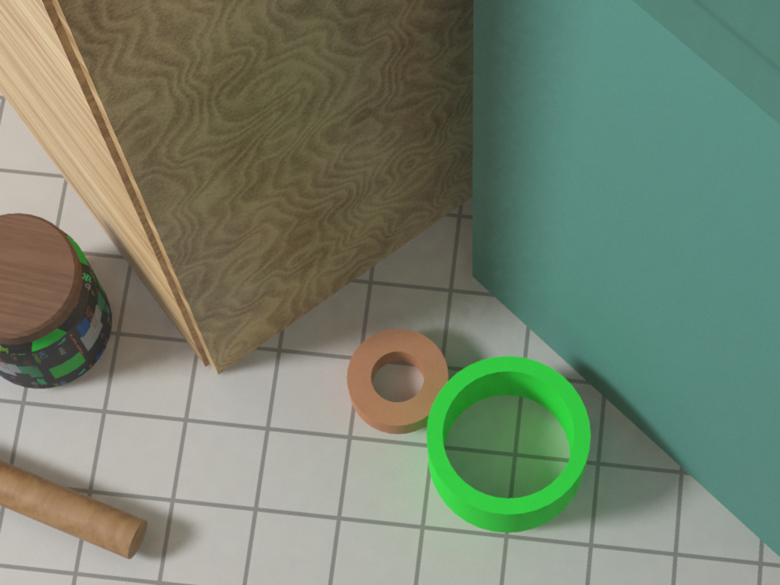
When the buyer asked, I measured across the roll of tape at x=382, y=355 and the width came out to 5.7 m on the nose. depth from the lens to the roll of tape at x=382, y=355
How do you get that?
5.7 m can't be right, so I'll go by the picture.
Actual size: about 5.7 cm
Opposite edges: (350, 358), (435, 399)
Apparent size = sqrt((435 - 350)^2 + (399 - 358)^2) = 94 px
Focal length: about 1850 px
Depth = focal length * actual size / apparent size = 1850 * 5.7 / 94 = 112.2 cm
